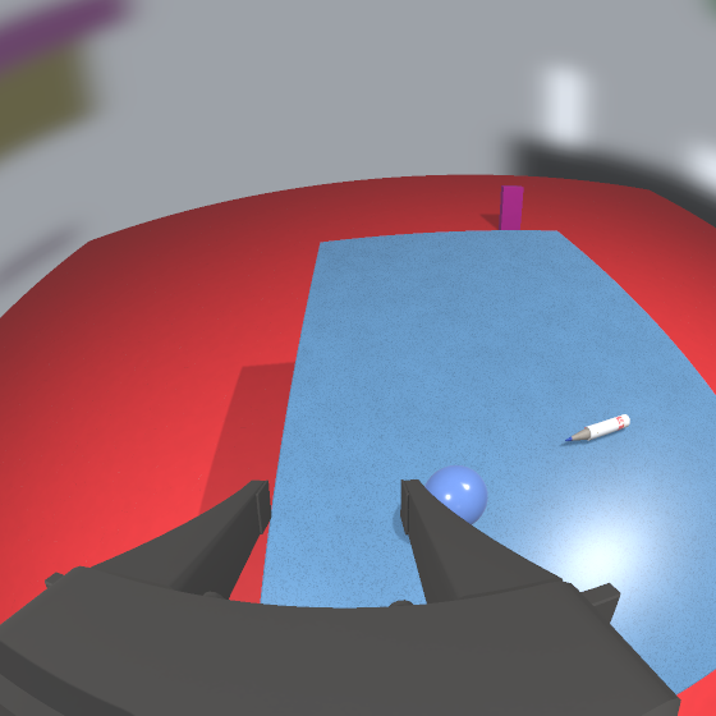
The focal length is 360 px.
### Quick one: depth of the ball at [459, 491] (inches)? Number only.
12

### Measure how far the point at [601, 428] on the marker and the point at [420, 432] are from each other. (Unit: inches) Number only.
9.5

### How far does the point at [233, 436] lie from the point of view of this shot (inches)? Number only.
48.7

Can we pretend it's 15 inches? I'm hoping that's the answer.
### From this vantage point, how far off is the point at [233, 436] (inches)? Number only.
48.7

